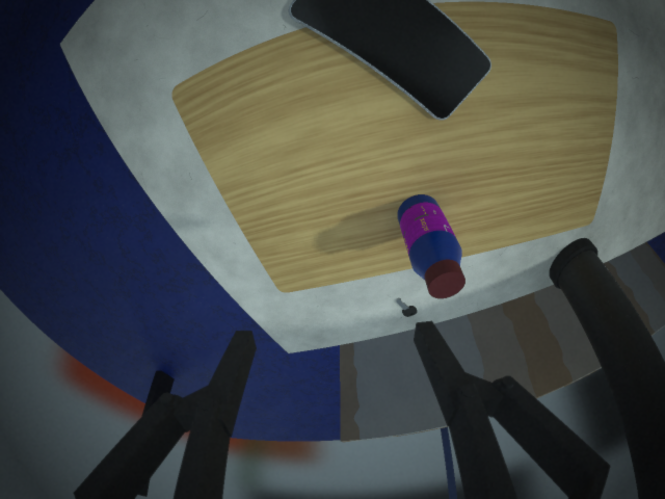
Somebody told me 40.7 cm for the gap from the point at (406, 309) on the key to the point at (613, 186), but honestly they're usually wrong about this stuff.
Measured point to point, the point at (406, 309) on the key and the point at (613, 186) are 34.8 cm apart.
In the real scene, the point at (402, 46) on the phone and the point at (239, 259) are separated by 27.1 cm, point to point.
